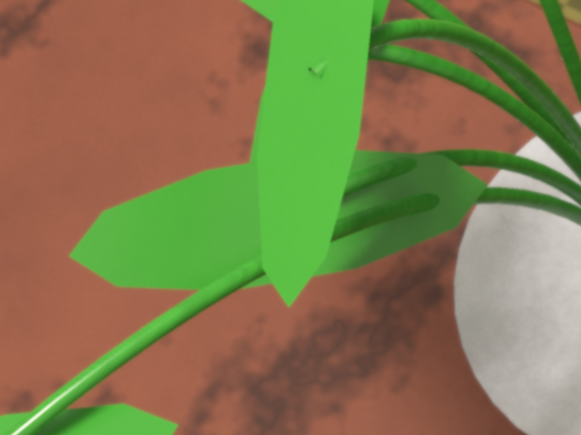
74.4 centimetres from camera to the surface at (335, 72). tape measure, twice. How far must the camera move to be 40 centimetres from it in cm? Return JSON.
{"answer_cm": 34.4}
